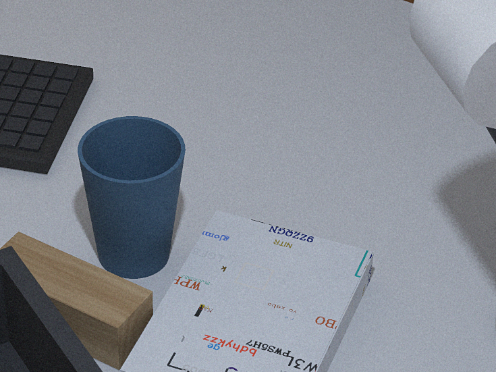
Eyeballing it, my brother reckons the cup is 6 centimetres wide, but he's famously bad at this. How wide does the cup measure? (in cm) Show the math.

Distance from the camera ≈ 106.7 cm
Endpoints: (88, 205), (178, 187)
Size in pixels = √((178 − 88)² + (205 − 187)²) = 92 px
Focal length ≈ 1530 px
True size = distance from the camera × size in pixels / focal length = 106.7 × 92 / 1530 = 6.4 cm
